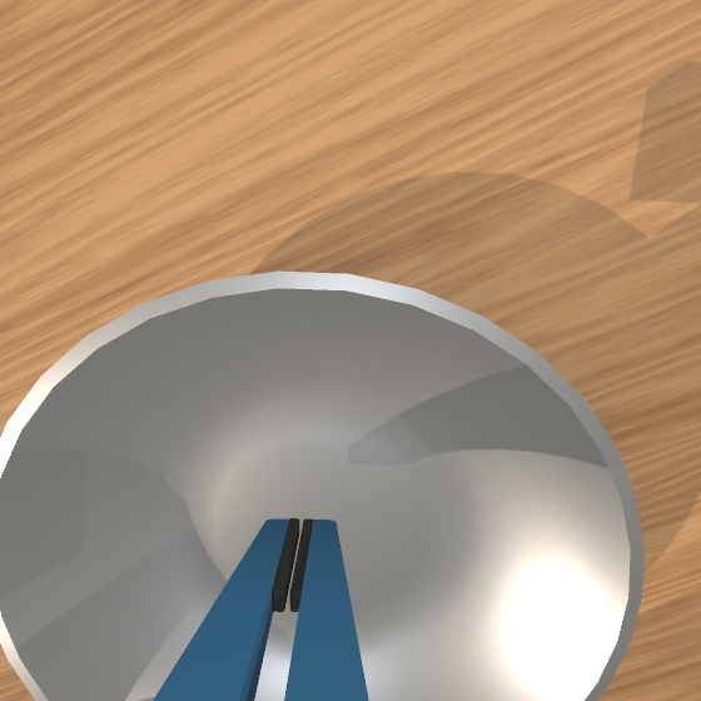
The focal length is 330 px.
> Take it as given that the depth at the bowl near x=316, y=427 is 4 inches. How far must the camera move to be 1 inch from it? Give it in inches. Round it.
3 inches
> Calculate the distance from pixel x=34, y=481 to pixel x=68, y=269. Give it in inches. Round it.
2 inches
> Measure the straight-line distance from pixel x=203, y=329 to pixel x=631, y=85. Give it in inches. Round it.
5 inches
